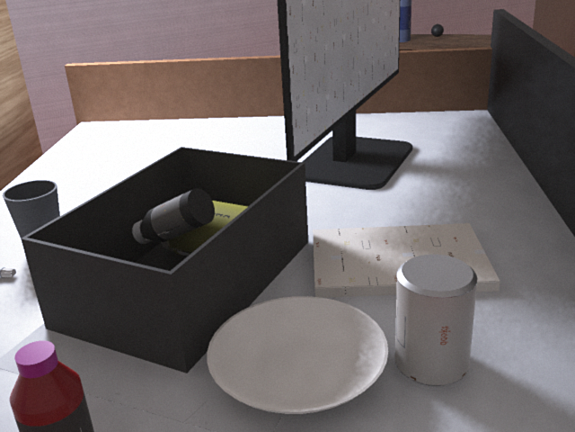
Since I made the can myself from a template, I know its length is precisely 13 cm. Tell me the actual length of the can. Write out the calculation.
Real size = 13.0 cm (your figure)
Answer: 13.0 cm
